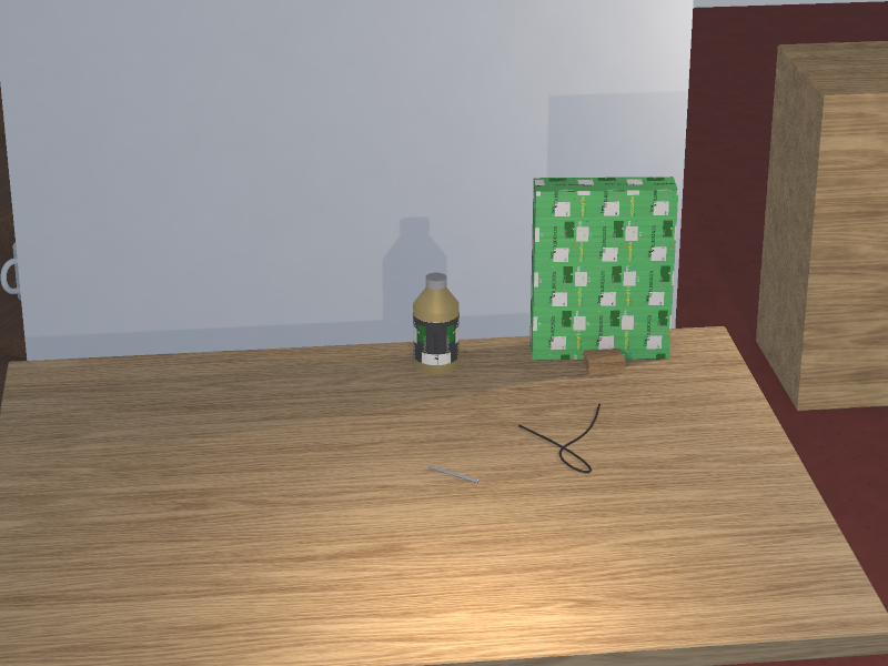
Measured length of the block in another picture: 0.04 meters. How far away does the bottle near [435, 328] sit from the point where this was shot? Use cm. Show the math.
True size ≈ 14.5 cm
Edge pixels: (436, 273), (436, 374)
Apparent size = 374 − 273 = 101 px
Focal length ≈ 2030 px
Depth = focal length × true size ÷ apparent size = 2030 × 14.5 ÷ 101 = 291.4 cm
